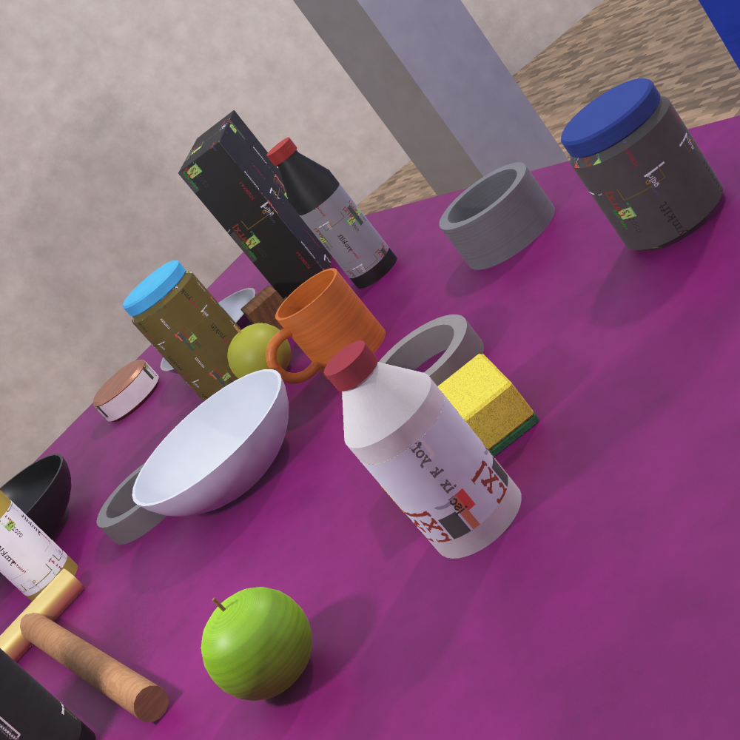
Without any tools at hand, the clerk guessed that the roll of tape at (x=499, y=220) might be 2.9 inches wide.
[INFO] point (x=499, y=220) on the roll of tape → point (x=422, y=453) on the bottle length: 15.6 inches
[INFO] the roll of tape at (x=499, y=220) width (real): 3.7 inches
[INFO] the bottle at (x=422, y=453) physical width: 2.5 inches
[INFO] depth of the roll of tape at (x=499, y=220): 39.4 inches
